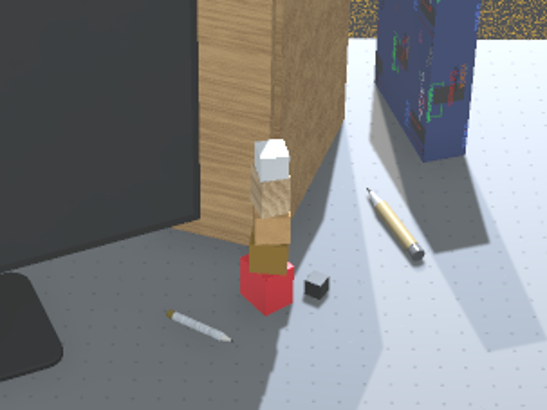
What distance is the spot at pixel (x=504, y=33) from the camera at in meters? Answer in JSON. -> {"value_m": 3.91}
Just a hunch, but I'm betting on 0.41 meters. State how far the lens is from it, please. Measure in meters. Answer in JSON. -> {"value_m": 3.91}
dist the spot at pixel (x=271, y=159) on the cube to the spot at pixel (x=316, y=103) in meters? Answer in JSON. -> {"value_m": 0.28}
